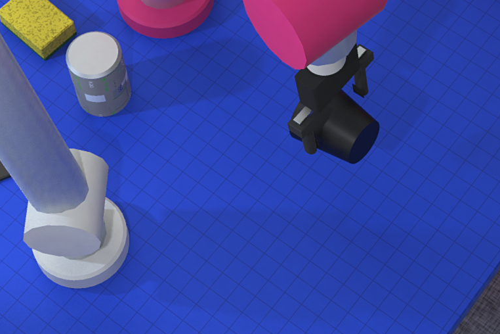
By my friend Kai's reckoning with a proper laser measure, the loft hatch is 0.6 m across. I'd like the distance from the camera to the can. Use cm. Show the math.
Real size ≈ 7.3 cm
Edges: (72, 80), (125, 67)
Size in pixels = √((125 − 72)² + (80 − 67)²) = 55 px
Focal length ≈ 1350 px
Depth = focal length × real size ÷ size in pixels = 1350 × 7.3 ÷ 55 = 179.2 cm
